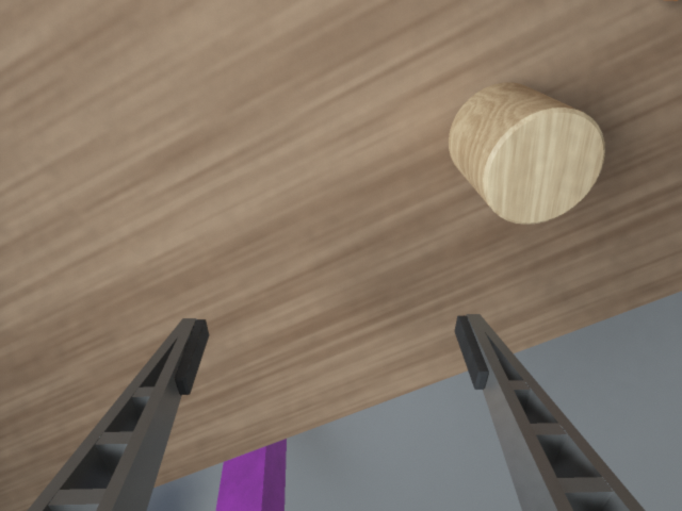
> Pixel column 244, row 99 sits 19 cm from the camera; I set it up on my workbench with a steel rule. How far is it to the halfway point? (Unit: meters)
0.095 meters
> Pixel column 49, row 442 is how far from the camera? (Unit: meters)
0.301 meters
